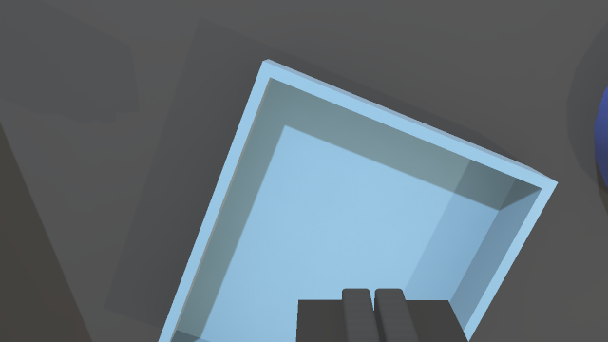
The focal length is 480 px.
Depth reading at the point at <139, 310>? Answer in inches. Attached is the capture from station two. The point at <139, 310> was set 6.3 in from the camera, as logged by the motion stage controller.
6.3 in.
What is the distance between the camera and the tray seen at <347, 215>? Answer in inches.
5.8 in.
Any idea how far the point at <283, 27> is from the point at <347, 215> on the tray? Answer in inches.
2.3 in.
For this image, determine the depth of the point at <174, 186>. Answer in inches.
5.9 in.
